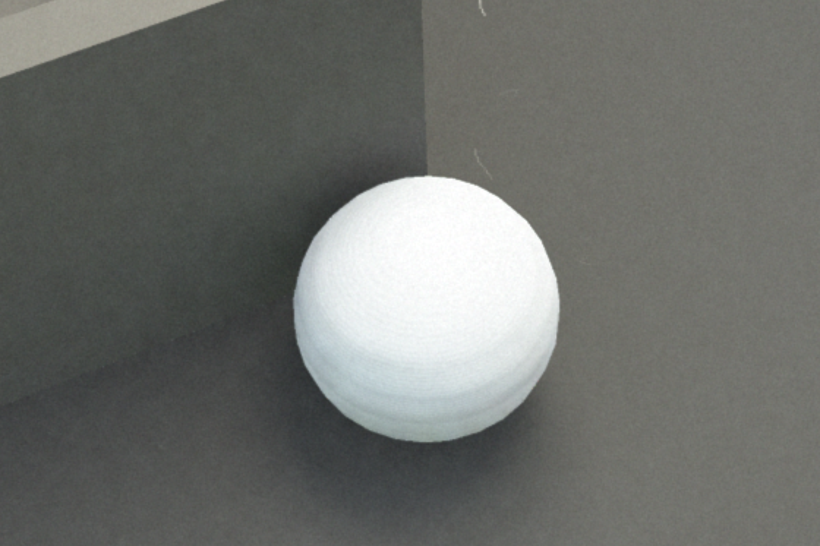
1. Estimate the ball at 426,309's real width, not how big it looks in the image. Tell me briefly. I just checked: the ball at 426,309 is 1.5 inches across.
1.5 inches, as you mentioned.
